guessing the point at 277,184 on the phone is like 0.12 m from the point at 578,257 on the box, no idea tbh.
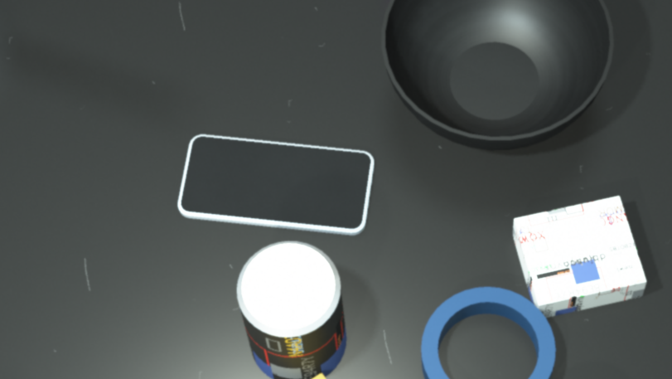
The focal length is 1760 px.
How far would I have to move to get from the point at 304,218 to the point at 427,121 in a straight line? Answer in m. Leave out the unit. 0.13
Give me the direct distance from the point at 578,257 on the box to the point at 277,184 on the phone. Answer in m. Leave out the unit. 0.25
